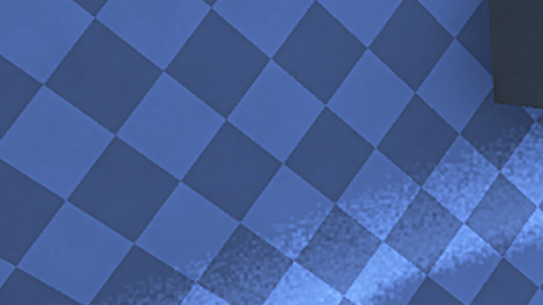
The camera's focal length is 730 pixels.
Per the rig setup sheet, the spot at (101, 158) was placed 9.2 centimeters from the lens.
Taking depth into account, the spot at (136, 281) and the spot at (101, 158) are 1.6 centimeters apart.
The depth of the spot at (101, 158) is 9.2 centimeters.
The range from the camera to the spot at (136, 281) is 9.5 centimeters.
